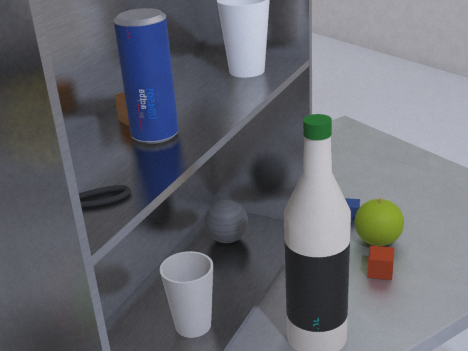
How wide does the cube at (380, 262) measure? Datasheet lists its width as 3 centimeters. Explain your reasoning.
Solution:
True size ≈ 3.0 cm (given)
There's nothing to calculate: the width is 3.0 cm.
